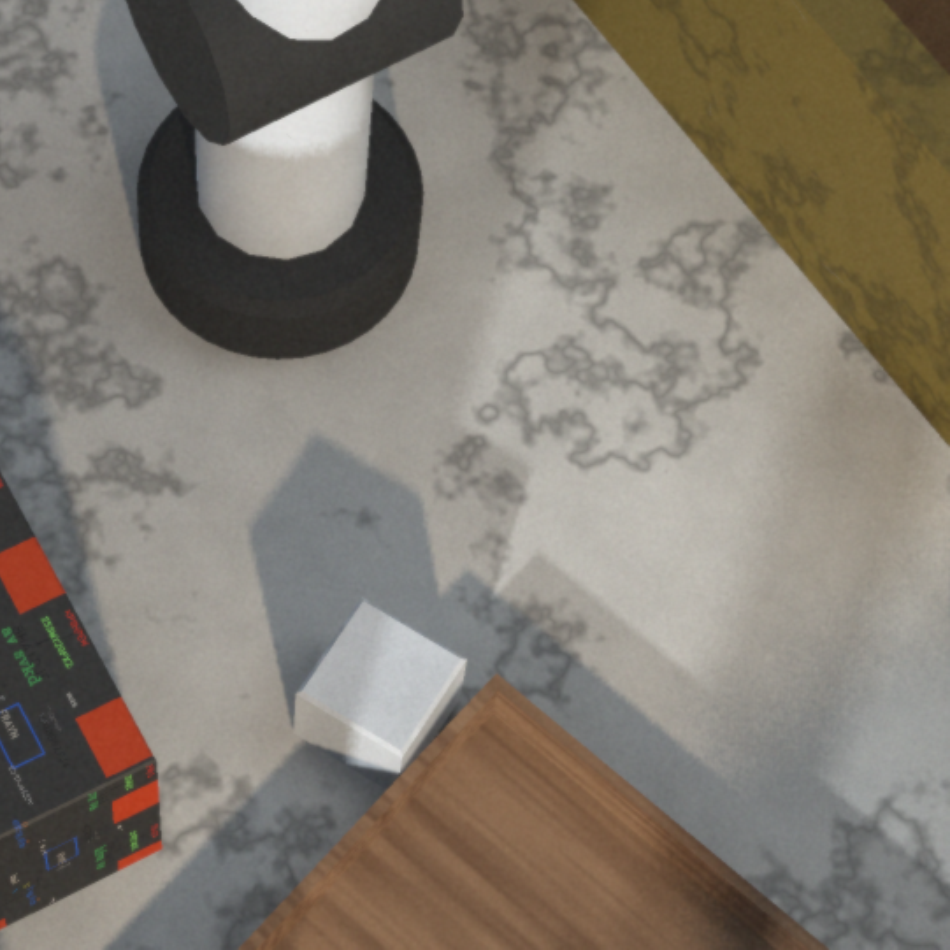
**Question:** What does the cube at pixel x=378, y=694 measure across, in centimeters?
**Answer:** Approximately 4 centimeters.

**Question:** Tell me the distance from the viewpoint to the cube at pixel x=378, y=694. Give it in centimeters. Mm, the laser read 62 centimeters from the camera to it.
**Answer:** It's 62 centimeters, as stated.

